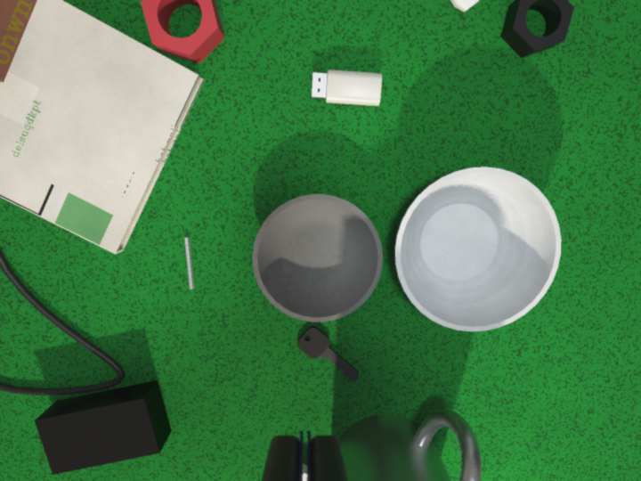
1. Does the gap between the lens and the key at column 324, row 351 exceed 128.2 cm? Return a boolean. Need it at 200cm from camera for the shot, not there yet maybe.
False
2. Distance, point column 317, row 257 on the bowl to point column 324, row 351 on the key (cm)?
6.5 cm
